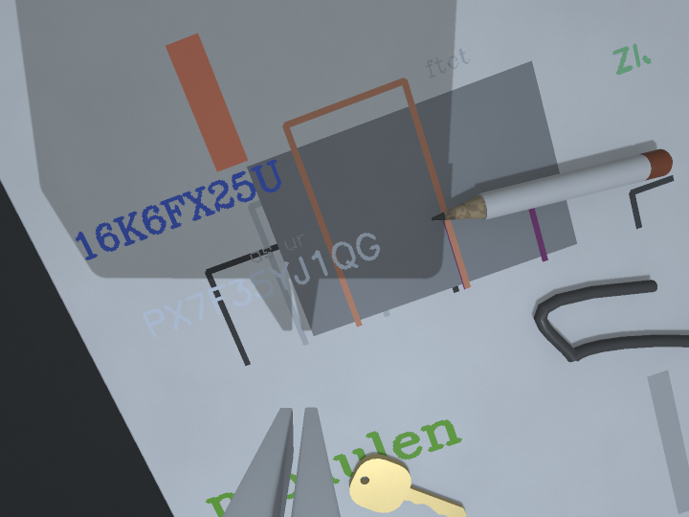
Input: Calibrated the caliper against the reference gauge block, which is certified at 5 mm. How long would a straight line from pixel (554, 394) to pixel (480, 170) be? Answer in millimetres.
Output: ~99 mm
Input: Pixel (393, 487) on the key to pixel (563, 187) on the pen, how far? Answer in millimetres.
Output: ~139 mm
